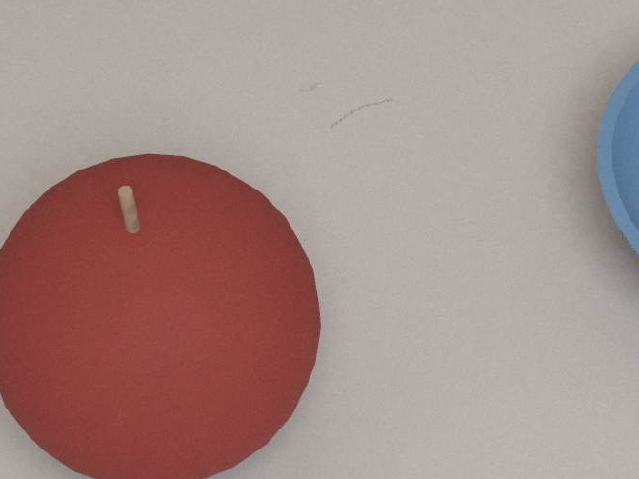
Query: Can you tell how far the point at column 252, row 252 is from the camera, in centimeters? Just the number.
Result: 32.9
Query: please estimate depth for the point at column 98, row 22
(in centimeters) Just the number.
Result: 43.5
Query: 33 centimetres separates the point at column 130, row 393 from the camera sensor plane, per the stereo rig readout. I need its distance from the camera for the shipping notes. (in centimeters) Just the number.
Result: 33
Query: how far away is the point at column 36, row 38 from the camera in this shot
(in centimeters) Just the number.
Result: 44.6
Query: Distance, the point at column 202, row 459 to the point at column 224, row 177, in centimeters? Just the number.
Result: 5.3
